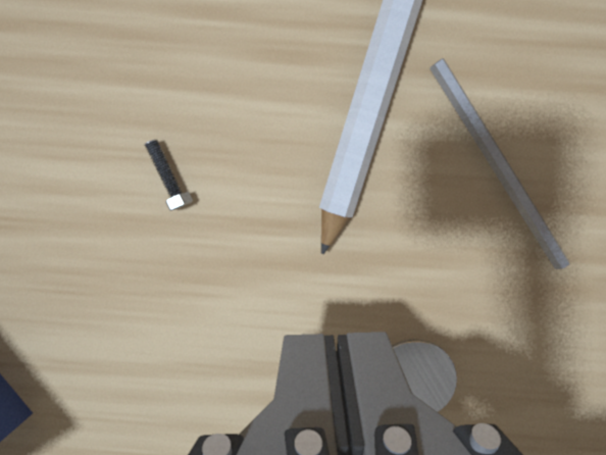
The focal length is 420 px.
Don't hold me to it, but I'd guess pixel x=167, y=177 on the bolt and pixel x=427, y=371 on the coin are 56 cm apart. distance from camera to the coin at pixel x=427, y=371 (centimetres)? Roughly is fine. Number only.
12

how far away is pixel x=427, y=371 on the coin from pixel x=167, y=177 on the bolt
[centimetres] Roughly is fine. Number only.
9

